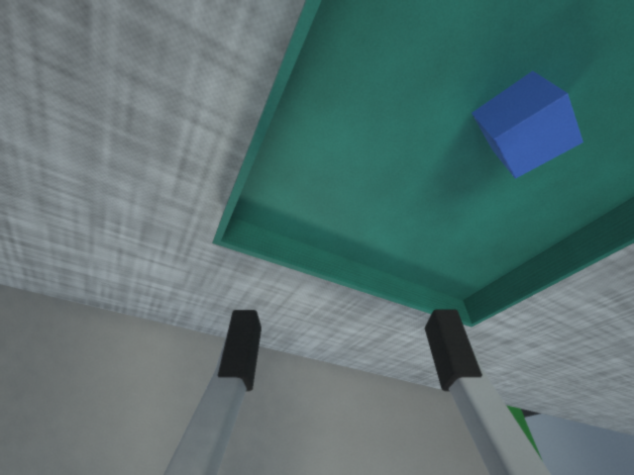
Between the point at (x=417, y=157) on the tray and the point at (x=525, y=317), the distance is 203 millimetres.
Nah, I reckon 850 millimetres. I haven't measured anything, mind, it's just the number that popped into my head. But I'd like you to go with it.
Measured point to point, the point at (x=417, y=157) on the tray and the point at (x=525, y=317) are 203 millimetres apart.
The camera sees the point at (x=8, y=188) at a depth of 161 millimetres.
